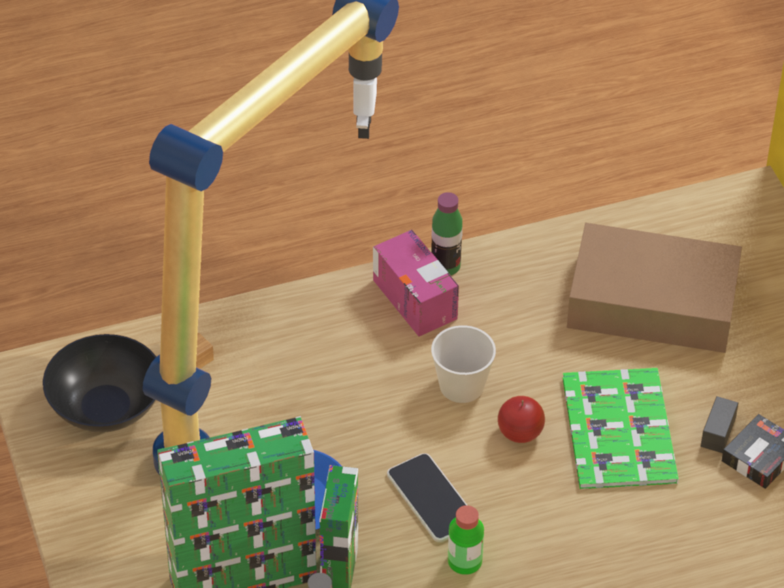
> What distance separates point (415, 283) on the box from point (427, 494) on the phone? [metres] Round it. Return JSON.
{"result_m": 0.3}
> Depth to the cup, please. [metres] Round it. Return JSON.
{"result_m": 3.7}
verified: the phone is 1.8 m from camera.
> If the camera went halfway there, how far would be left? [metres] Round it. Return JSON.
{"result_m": 0.9}
